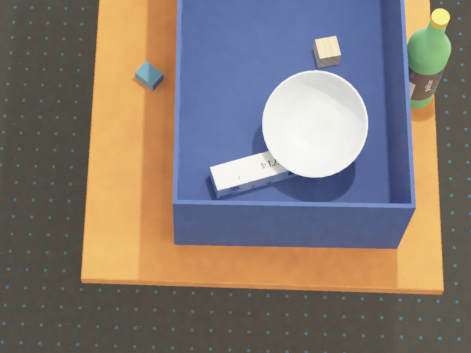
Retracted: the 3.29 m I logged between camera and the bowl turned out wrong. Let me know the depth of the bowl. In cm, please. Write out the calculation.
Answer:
True span ≈ 18.7 cm
Edges: (262, 123), (367, 123)
Apparent span = 367 - 262 = 105 px
Focal length ≈ 1330 px
Distance from the camera = focal length * true span / apparent span = 1330 * 18.7 / 105 = 236.9 cm
